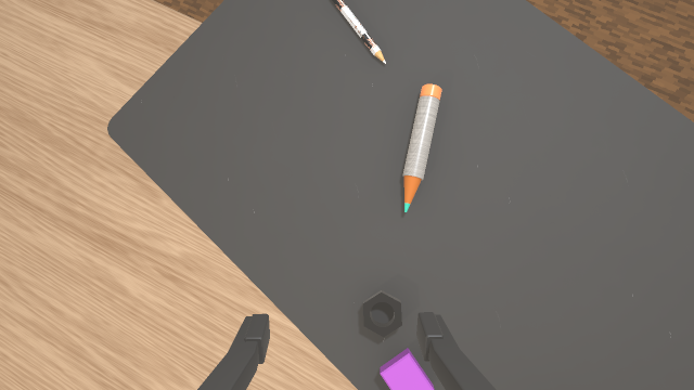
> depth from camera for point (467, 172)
0.352 m
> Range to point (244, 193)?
0.371 m
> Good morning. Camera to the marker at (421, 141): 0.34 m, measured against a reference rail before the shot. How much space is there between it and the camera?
0.34 m
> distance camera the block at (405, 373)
0.315 m
